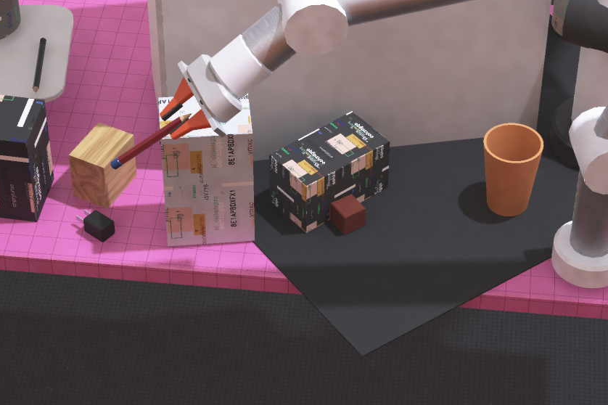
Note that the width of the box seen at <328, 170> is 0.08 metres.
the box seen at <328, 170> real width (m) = 0.08
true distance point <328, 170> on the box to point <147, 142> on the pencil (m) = 0.28
